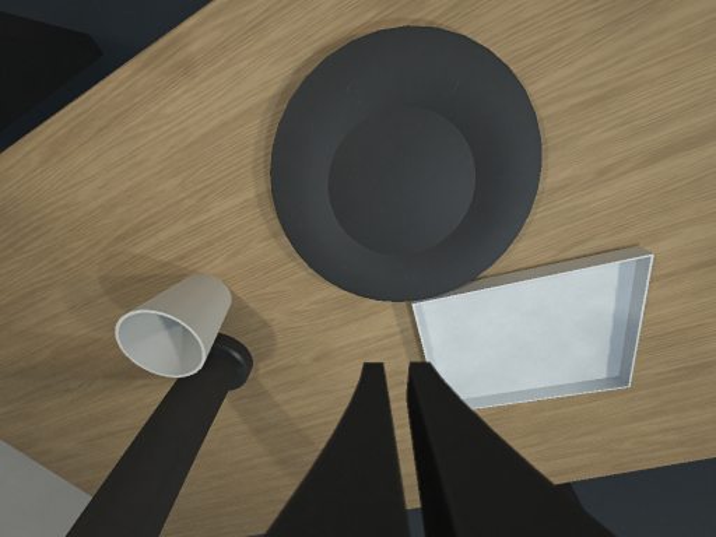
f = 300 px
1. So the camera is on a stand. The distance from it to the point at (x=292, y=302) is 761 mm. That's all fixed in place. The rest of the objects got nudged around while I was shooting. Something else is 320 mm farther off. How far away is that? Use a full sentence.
That comes to 1081 mm.
